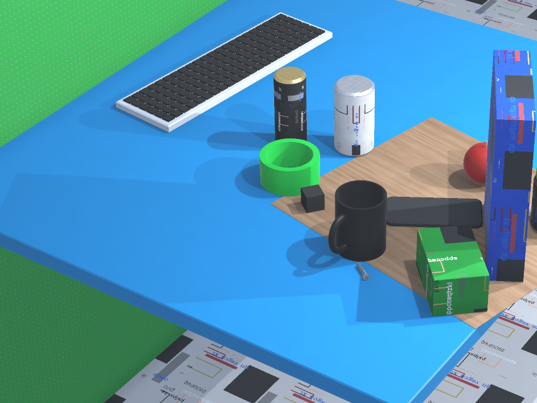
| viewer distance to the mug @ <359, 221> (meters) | 2.2 |
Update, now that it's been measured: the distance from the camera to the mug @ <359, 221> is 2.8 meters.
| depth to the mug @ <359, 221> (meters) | 2.8 |
